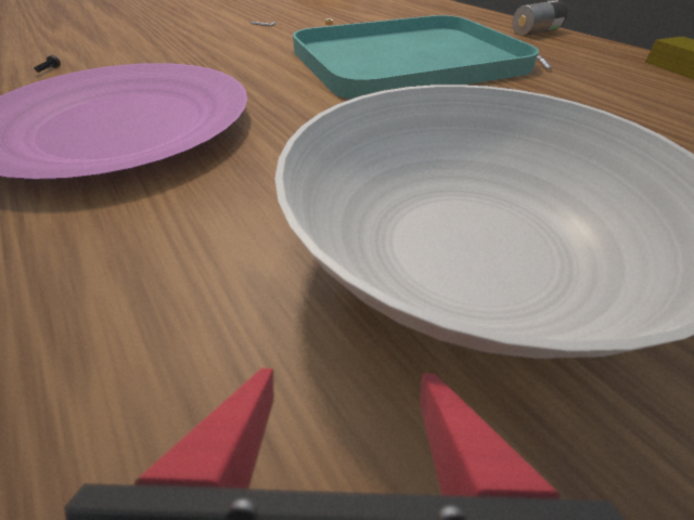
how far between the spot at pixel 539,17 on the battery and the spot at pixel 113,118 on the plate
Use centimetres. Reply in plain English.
Somewhere around 48.8 cm.
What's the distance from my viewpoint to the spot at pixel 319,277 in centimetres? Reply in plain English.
19.2 cm.
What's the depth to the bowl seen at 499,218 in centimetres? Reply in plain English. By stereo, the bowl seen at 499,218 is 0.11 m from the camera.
The camera is 11 cm from the bowl seen at 499,218.
